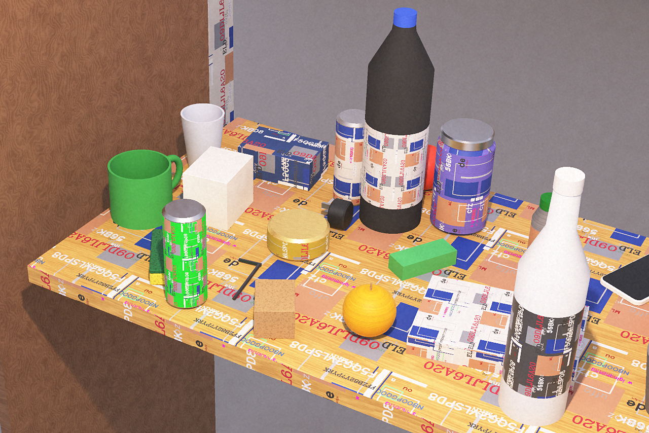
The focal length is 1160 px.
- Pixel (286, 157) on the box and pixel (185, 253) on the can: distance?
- about 0.34 m
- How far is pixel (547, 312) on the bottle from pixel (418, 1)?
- about 3.43 m
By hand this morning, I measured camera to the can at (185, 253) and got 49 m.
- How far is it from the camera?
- Roughly 1.41 m. The 49 m figure must have the wrong number or unit.
